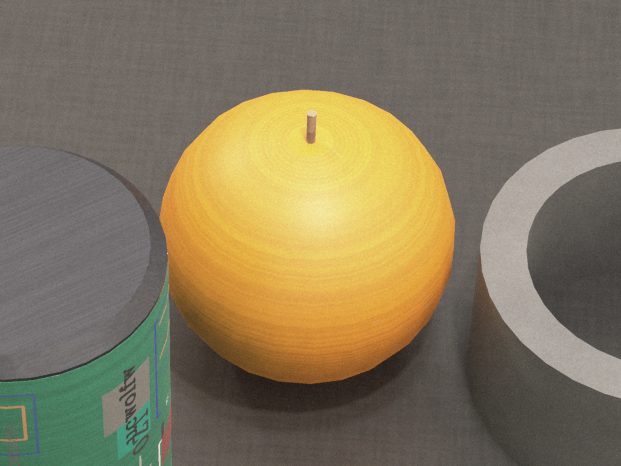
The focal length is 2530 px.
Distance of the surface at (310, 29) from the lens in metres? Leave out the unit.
0.809

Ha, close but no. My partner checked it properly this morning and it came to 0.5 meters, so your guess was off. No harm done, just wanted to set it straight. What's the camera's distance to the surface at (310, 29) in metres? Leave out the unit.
0.5

